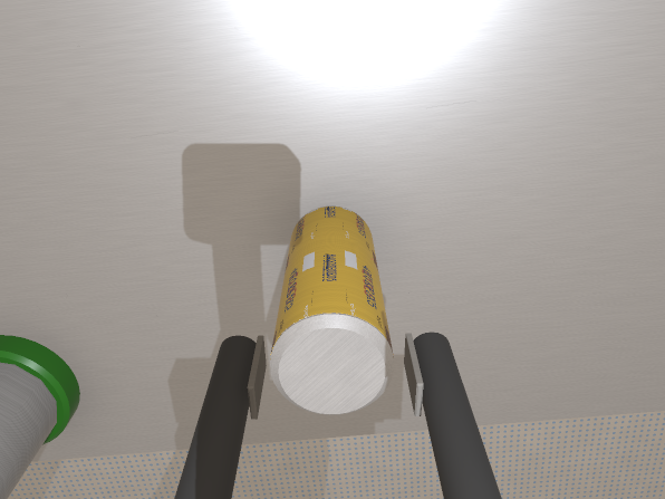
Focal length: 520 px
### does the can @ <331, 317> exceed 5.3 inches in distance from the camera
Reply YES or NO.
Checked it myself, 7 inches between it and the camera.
YES

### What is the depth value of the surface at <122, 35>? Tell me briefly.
The depth is 9.6 inches.

